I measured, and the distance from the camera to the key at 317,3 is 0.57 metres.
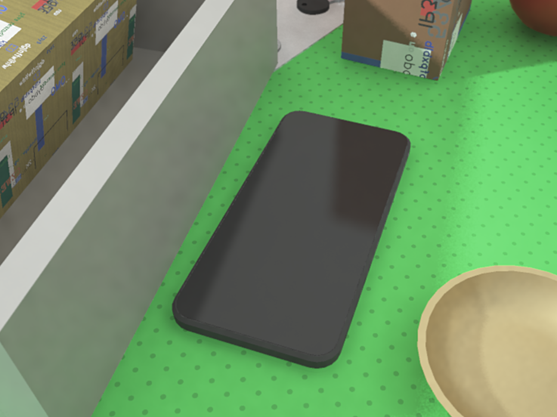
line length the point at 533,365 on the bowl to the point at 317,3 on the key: 0.388 metres
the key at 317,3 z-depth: 0.57 metres
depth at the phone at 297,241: 0.36 metres
